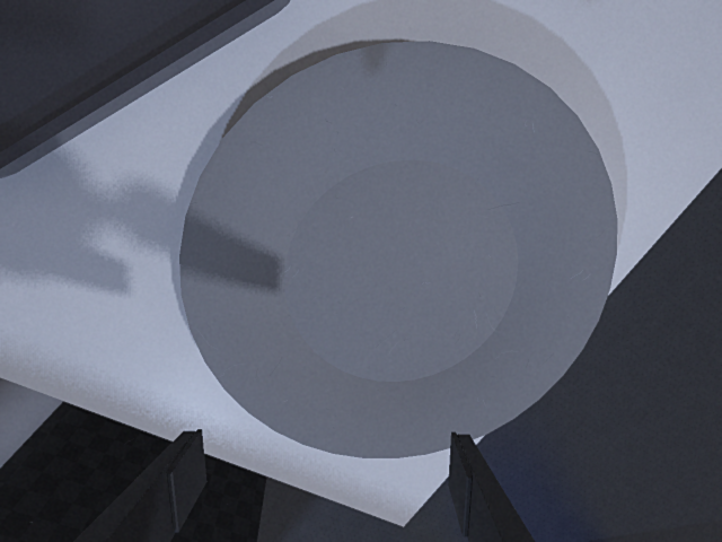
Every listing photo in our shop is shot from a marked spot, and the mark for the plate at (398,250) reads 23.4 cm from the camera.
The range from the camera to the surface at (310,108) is 19.1 cm.
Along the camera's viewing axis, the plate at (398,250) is 23.4 cm out.
